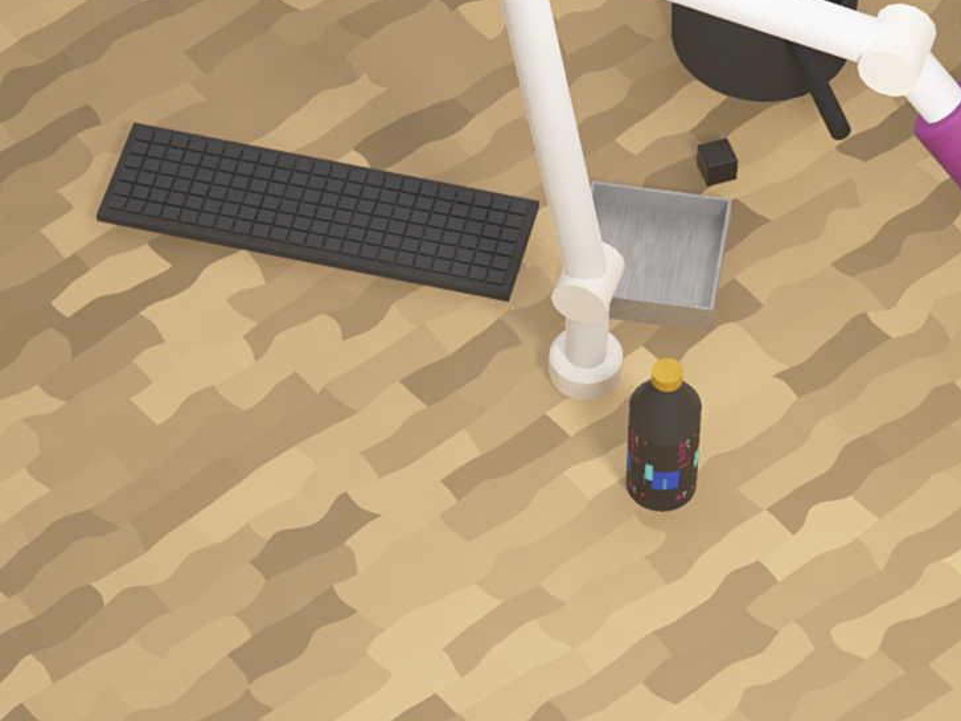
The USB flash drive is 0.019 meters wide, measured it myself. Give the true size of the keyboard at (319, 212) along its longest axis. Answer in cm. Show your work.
Distance from the camera ≈ 427.6 cm
Opposite edges: (114, 170), (523, 251)
Size in pixels = √((523 − 114)² + (251 − 170)²) = 417 px
Focal length ≈ 4180 px
Actual size = distance from the camera × size in pixels / focal length = 427.6 × 417 / 4180 = 42.7 cm
